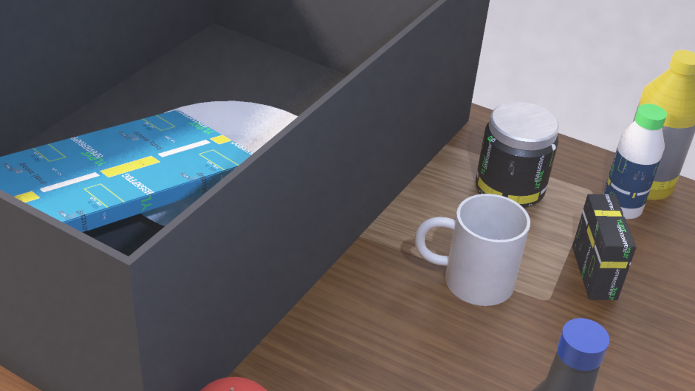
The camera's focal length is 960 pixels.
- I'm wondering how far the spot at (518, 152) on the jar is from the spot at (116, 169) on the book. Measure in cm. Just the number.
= 42
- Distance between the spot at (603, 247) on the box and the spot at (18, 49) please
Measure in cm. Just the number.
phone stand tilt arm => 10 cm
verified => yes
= 64.7
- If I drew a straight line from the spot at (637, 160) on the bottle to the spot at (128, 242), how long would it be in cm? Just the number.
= 54.2
